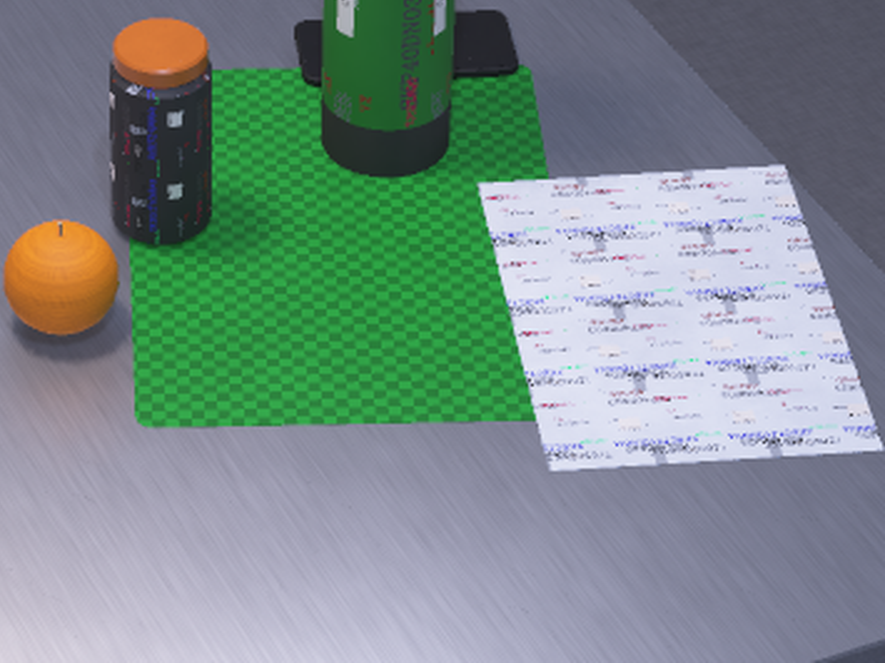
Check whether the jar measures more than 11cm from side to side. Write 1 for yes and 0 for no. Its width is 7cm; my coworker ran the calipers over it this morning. 0
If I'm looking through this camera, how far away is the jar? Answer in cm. 301cm
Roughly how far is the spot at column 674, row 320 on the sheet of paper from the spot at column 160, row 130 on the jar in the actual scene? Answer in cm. 38cm
